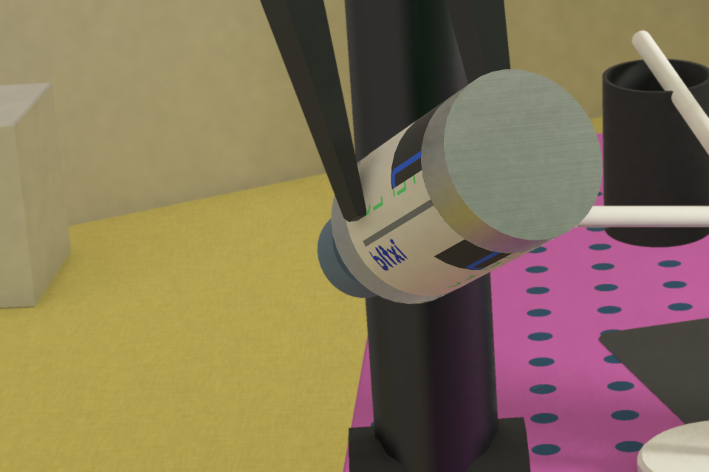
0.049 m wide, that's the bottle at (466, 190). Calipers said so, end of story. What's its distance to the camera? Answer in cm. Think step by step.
Actual size ~ 4.9 cm (as stated)
Endpoints: (409, 125), (503, 265)
Apparent size = sqrt((503 - 409)**2 + (265 - 125)**2) = 169 px
Focal length ~ 2100 px
Distance from the camera = focal length * actual size / apparent size = 2100 * 4.9 / 169 = 60.9 cm
